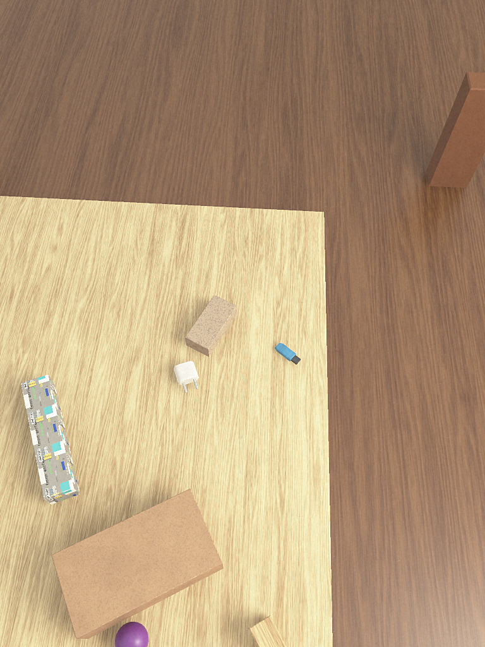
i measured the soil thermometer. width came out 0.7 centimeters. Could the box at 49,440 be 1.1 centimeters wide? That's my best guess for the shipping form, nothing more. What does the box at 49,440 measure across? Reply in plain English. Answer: Somewhere near 5 centimeters.
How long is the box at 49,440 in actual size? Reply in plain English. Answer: I make the box at 49,440 about 19.6 centimeters.
